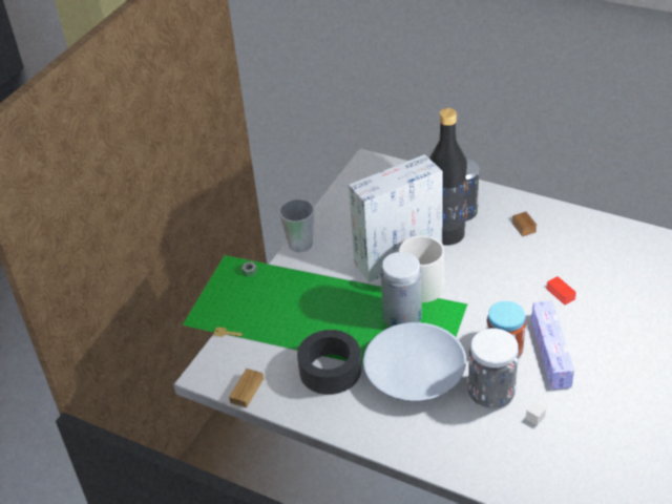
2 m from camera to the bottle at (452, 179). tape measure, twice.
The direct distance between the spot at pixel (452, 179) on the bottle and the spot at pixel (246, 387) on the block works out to 0.6 m.
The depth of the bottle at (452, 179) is 2 m.
